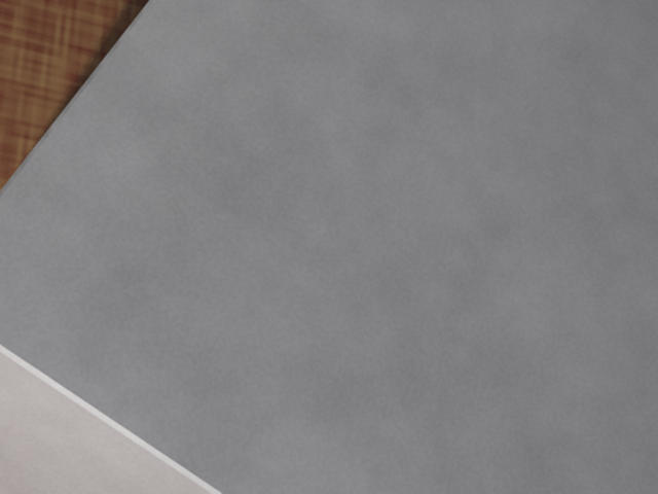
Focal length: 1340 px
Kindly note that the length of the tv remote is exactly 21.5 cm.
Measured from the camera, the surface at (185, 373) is 25.3 cm away.
